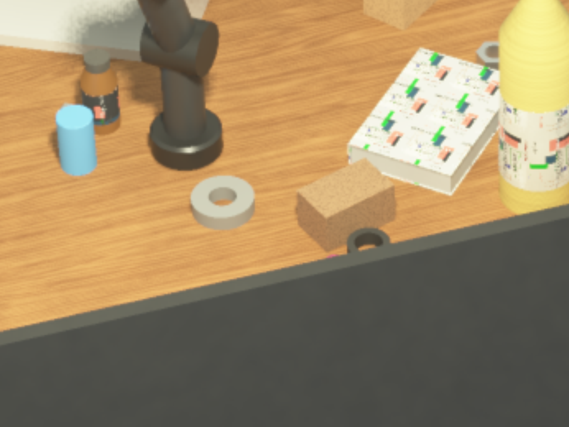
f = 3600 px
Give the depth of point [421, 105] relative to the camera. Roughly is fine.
4.2 m

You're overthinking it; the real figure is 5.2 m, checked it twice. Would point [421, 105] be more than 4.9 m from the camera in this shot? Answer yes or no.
yes

